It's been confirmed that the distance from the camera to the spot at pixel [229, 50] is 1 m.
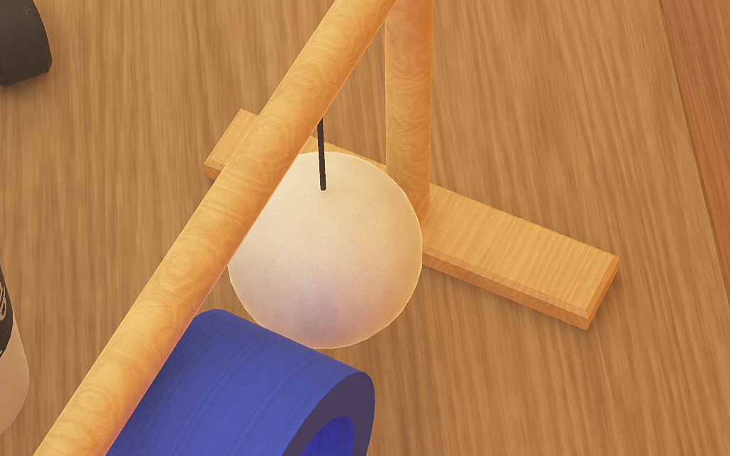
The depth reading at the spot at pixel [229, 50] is 1 m.
